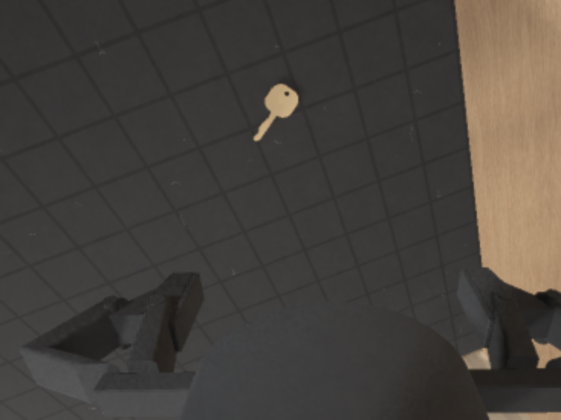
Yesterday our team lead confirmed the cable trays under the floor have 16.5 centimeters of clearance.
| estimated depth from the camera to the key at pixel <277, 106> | 31.4 centimeters |
